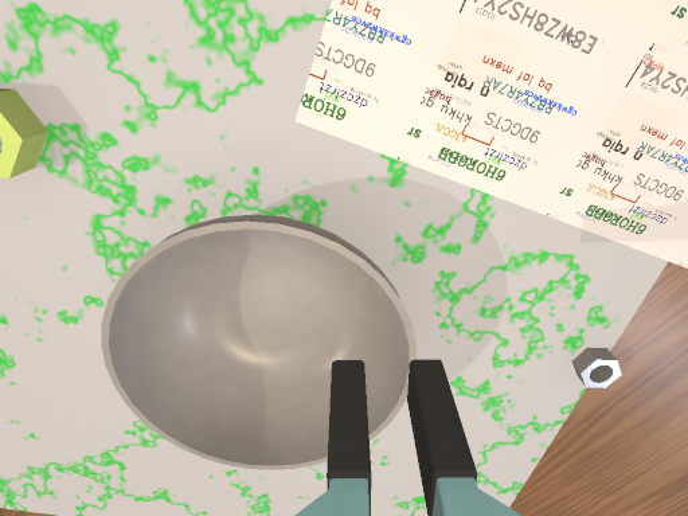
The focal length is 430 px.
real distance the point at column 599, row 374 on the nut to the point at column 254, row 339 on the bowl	7.4 inches
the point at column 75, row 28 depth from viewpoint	6.5 inches
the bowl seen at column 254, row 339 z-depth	8.9 inches
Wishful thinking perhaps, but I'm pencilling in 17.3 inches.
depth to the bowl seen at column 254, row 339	8.9 inches
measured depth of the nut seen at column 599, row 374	9.4 inches
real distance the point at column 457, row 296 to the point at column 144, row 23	7.1 inches
